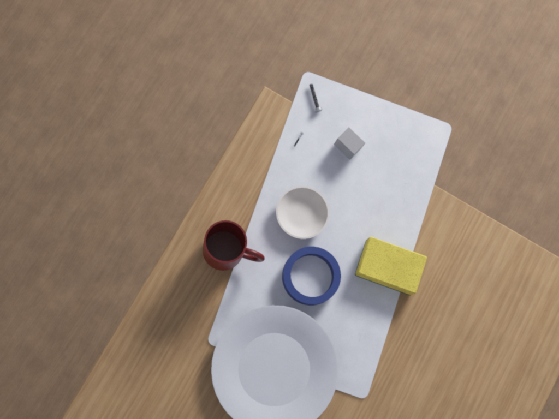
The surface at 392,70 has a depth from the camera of 2.66m.
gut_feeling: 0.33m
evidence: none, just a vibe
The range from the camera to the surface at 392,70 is 2.66m.
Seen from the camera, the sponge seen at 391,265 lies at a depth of 1.59m.
